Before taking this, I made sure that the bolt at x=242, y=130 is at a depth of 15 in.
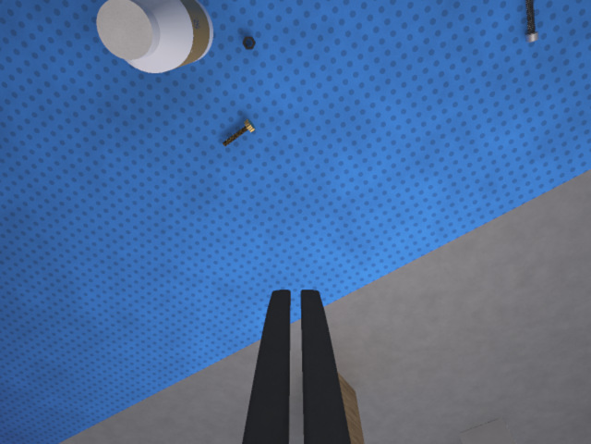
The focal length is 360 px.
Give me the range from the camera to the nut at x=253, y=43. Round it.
14 in
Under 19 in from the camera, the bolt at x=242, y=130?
yep
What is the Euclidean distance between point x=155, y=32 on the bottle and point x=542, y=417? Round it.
110 in
